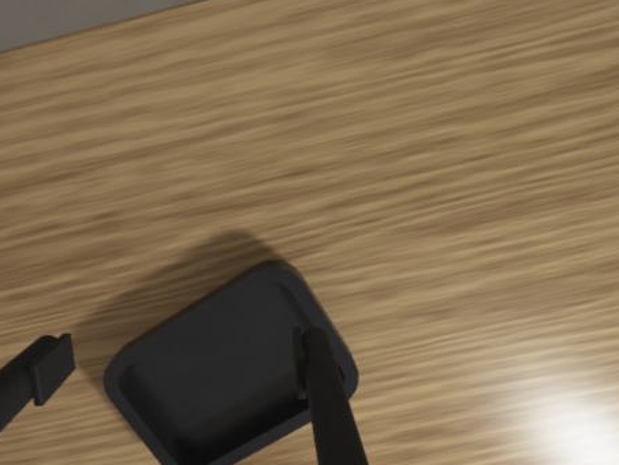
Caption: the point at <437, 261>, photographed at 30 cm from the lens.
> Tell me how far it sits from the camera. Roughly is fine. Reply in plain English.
The camera is 30 cm from the point at <437, 261>.
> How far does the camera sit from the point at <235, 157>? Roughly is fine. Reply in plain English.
28 cm from the camera.
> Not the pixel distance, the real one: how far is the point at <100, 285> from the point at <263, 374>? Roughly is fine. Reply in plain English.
It comes to 13 cm.
